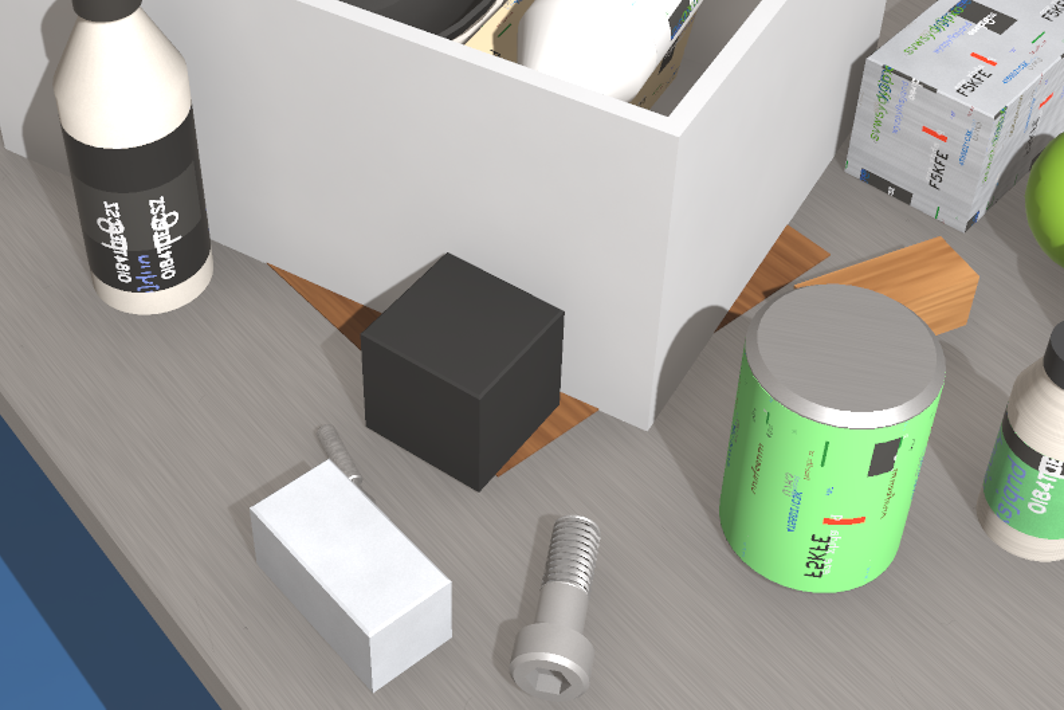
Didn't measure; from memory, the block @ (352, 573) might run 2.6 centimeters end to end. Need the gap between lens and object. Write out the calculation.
True size ≈ 8.7 cm
Opposite edges: (279, 490), (427, 654)
Apparent size = √((427 - 279)² + (654 - 490)²) = 221 px
Focal length ≈ 1730 px
Depth = focal length × true size / apparent size = 1730 × 8.7 / 221 = 68.1 cm
